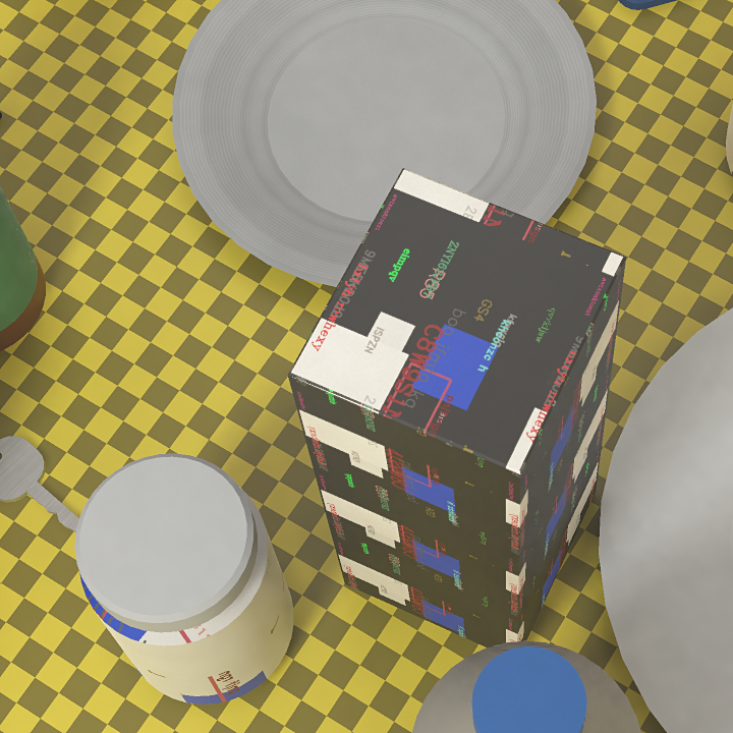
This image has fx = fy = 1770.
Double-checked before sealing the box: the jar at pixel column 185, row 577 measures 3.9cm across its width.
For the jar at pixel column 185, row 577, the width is 3.9cm.
